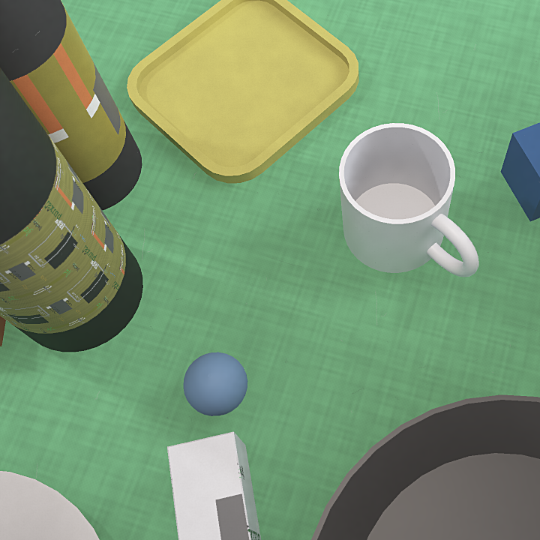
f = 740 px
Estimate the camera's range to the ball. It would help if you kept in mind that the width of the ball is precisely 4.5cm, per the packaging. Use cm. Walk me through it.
True span = 4.5 cm, as given
Edges: (184, 384), (247, 384)
Span in the image = 247 - 184 = 63 px
Depth = focal length * true span / span in the image = 740 * 4.5 / 63 = 52.9 cm
